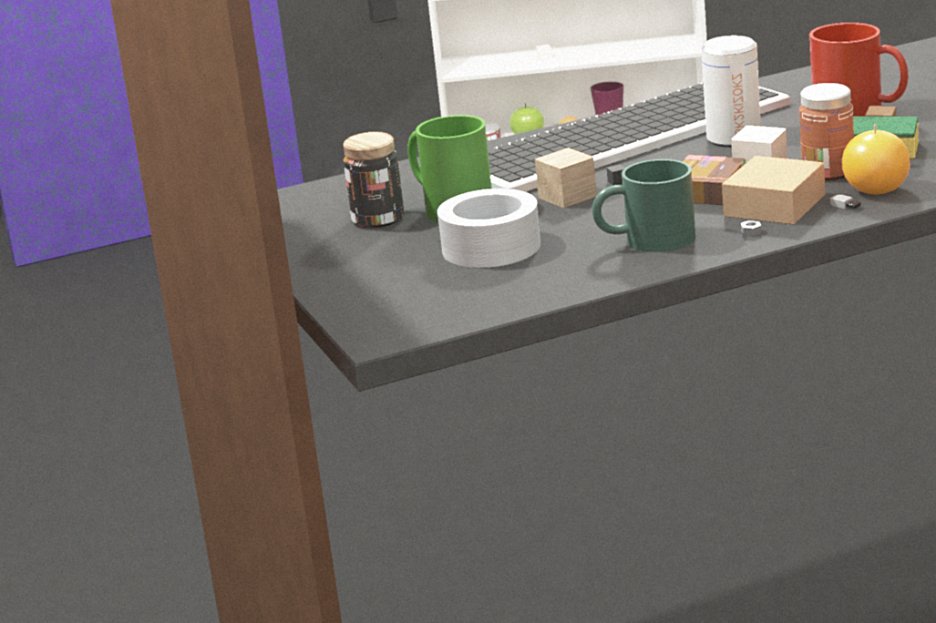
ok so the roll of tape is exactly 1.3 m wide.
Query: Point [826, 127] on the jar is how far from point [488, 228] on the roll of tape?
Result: roughly 0.41 m
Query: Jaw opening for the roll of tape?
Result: It looks closer to 0.1 m, so I'd double-check that 1.3 m.
